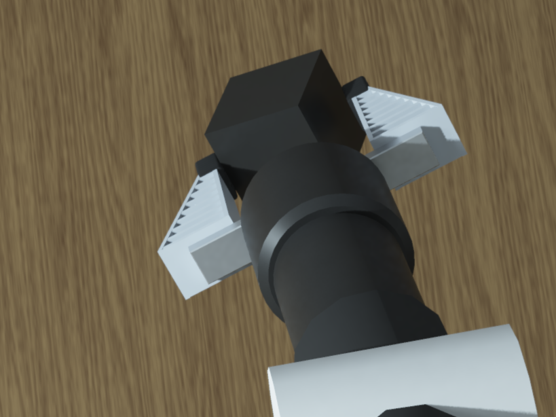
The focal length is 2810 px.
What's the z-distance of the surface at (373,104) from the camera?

around 119.9 centimeters

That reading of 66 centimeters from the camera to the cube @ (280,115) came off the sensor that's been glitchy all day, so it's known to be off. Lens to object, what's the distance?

around 120.2 centimeters

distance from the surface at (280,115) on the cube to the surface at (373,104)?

around 4 centimeters

